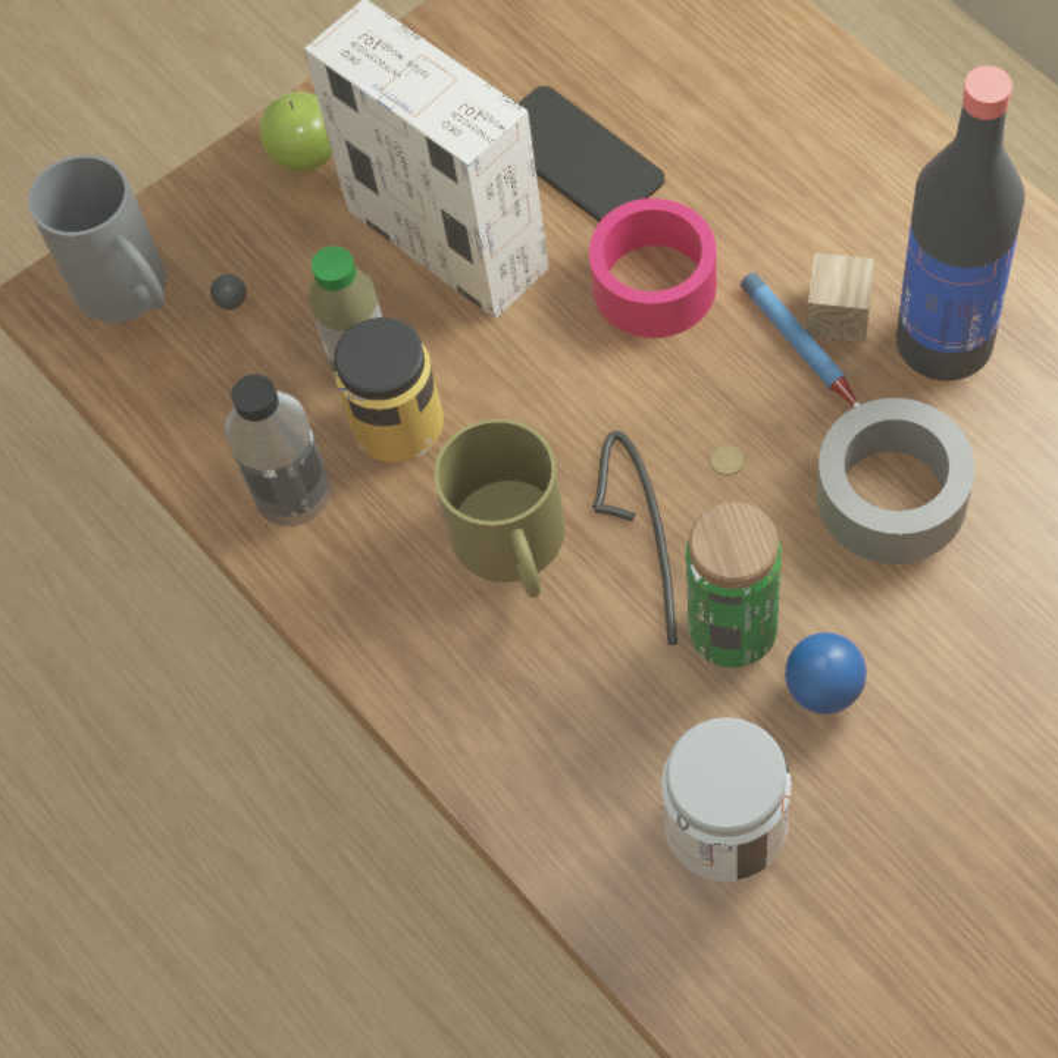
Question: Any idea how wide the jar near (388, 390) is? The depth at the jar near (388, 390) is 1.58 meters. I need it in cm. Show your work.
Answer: Depth = 158.0 cm (from the question)
Opposite edges: (342, 401), (433, 378)
Size in pixels = sqrt((433 - 342)^2 + (401 - 378)^2) = 94 px
Focal length ≈ 2060 px
Actual size = depth * size in pixels / focal length = 158.0 * 94 / 2060 = 7.2 cm
